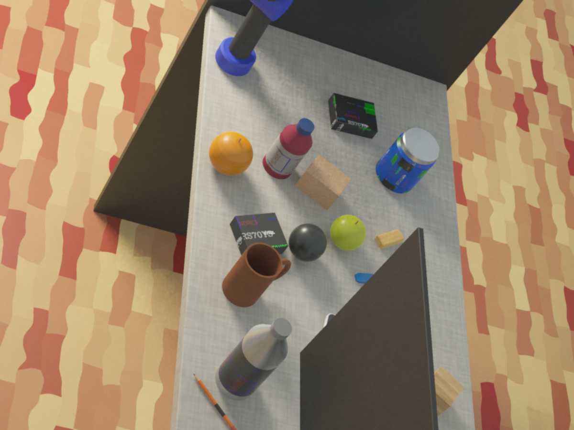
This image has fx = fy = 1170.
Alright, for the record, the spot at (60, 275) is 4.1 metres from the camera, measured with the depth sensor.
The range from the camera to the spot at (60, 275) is 4.1 metres.
